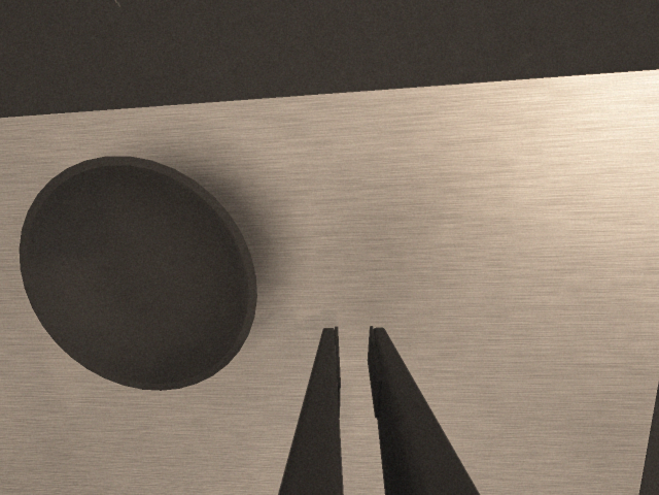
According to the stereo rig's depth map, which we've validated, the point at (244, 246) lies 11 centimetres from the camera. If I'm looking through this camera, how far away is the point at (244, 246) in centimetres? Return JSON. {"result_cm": 11}
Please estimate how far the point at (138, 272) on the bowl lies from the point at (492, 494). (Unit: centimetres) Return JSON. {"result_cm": 14}
